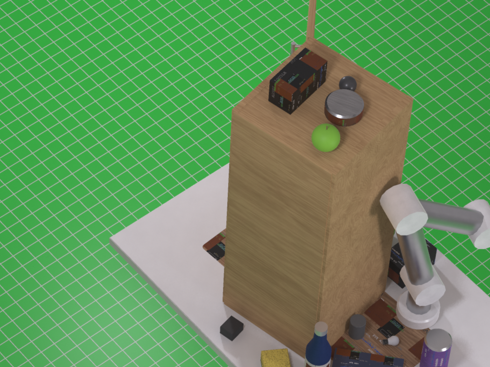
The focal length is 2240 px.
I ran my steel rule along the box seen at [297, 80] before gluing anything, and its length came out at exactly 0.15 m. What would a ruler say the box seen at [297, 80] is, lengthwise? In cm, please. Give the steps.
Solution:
True size ≈ 15.0 cm (given)
Answer: 15.0 cm
